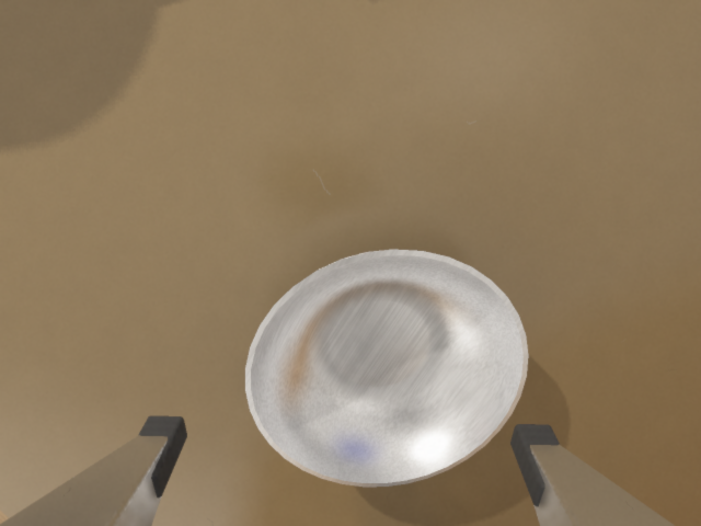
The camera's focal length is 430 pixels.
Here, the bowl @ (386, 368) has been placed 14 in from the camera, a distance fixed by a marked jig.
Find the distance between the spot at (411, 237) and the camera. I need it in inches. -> approx. 12.6 in
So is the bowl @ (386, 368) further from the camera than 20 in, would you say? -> no
